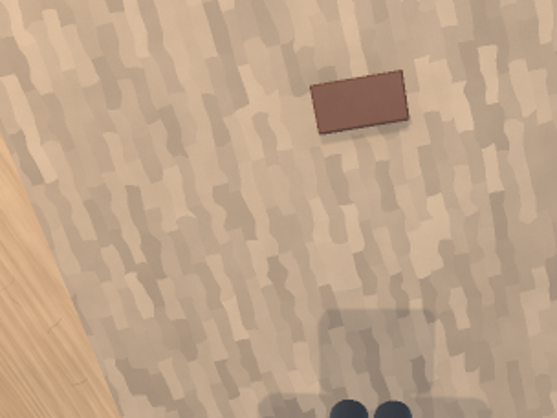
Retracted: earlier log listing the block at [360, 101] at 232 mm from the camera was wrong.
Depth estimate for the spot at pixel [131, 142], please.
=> 334 mm.
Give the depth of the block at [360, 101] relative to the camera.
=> 285 mm.
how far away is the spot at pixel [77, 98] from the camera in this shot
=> 337 mm.
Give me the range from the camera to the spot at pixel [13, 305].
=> 369 mm.
